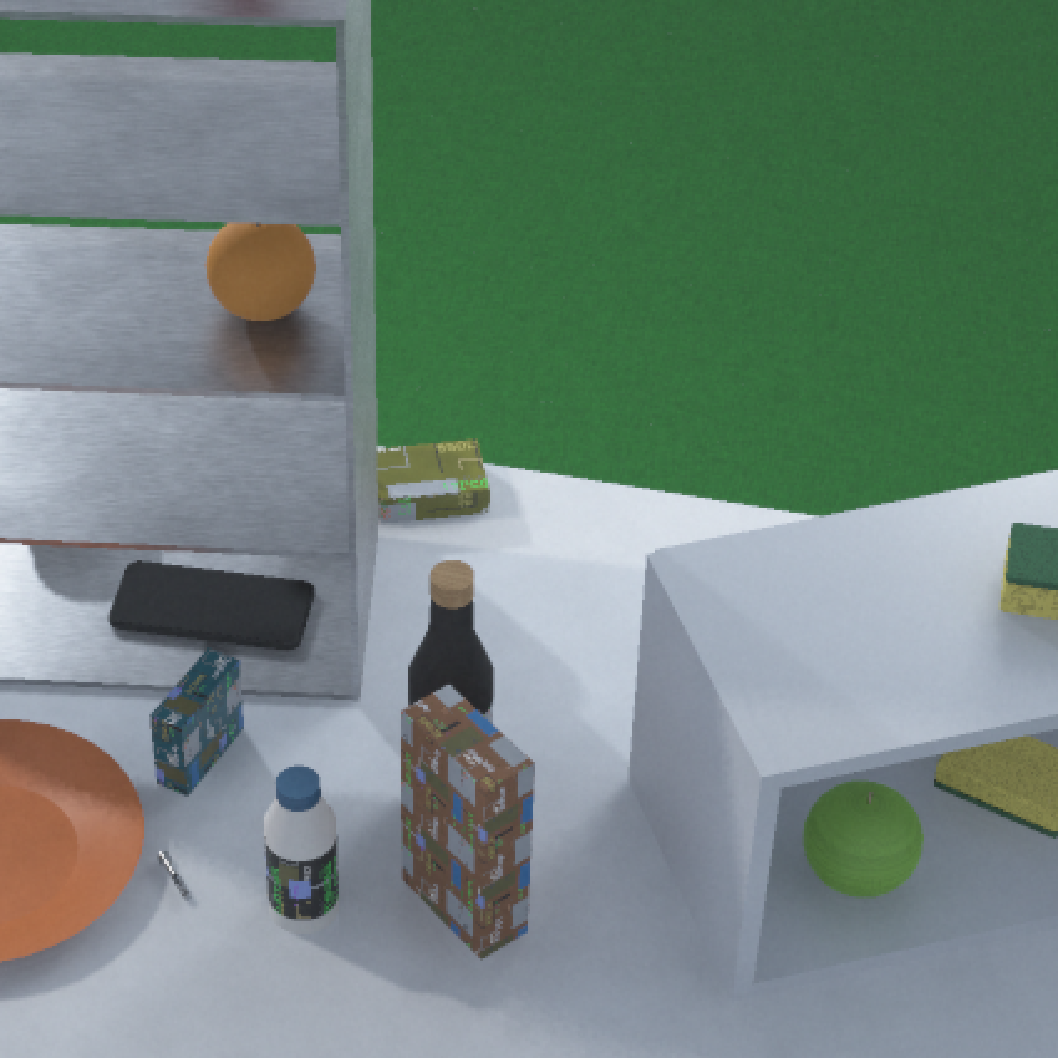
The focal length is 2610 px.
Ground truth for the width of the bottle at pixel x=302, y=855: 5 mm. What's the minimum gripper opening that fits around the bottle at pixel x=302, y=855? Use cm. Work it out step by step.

5 mm can't be right, so I'll go by the picture.
Depth ~ 177.4 cm
Edges: (265, 850), (334, 850)
Span in pixels = 334 - 265 = 69 px
True span = depth * span in pixels / focal length = 177.4 * 69 / 2610 = 4.7 cm
